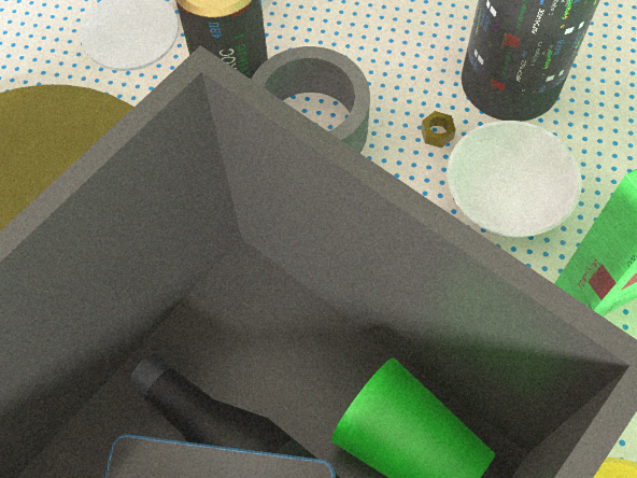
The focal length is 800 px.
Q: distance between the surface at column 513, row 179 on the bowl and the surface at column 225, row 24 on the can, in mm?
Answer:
265
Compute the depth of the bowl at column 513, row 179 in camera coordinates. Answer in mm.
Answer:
668
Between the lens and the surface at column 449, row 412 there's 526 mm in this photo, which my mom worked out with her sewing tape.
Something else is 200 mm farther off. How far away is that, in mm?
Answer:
726
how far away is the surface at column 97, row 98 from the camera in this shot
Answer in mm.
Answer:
687
